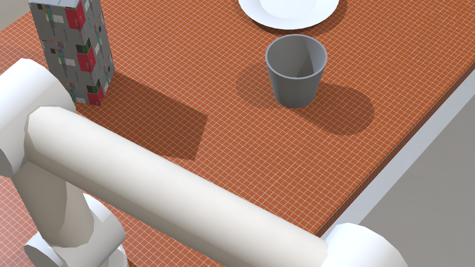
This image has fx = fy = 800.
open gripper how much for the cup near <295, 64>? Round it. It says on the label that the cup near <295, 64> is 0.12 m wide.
0.12 m
